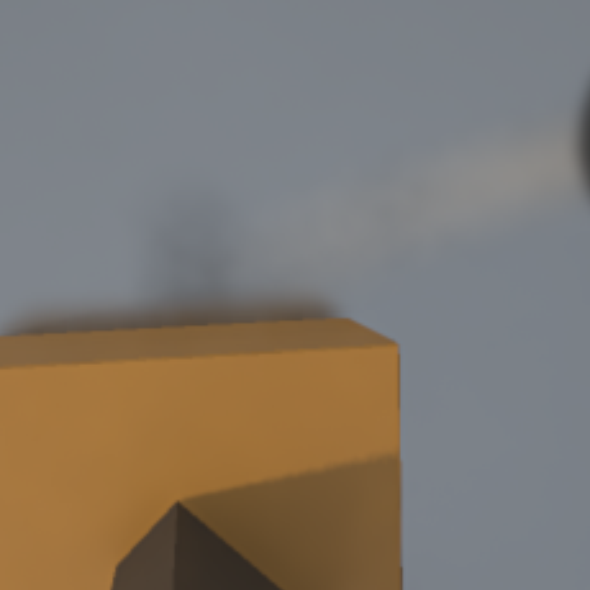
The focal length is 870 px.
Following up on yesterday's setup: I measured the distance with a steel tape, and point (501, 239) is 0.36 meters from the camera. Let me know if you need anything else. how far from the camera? 0.36 meters.
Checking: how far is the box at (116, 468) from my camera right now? 0.256 meters.
